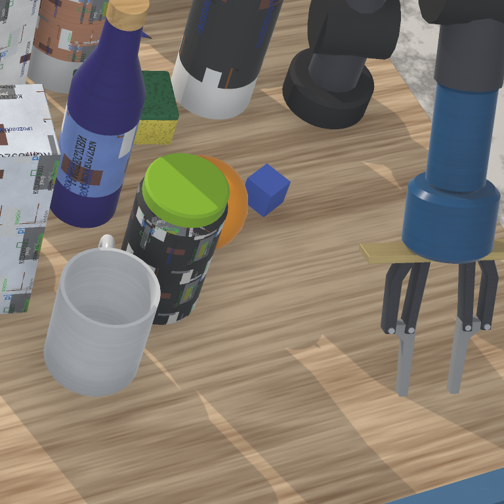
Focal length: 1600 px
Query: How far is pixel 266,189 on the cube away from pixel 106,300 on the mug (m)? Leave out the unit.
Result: 0.2
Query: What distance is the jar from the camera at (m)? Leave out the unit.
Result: 1.21
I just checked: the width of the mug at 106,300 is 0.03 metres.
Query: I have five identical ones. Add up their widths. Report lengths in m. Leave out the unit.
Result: 0.15
